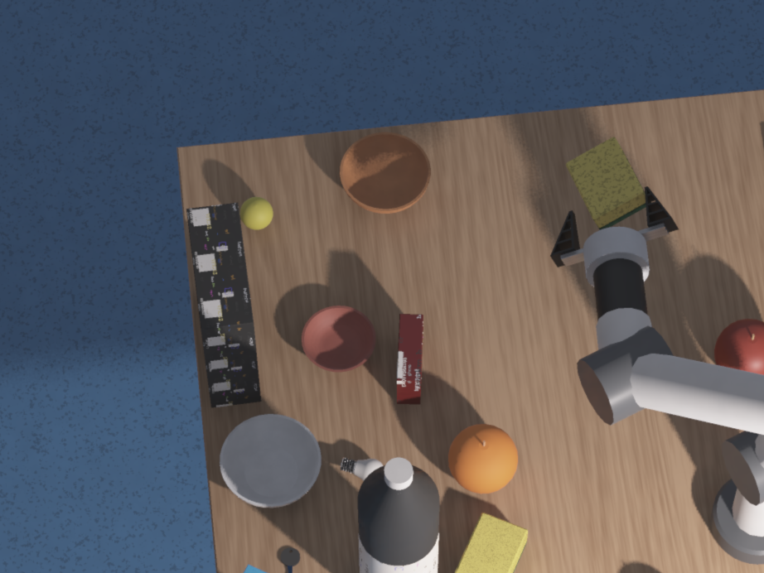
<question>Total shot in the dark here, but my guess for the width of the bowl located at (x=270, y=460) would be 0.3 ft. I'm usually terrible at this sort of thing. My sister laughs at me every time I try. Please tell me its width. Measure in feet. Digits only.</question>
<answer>0.4</answer>
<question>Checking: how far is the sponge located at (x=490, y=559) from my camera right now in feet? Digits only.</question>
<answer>11</answer>
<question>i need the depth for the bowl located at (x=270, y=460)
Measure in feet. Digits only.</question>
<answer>11.3</answer>
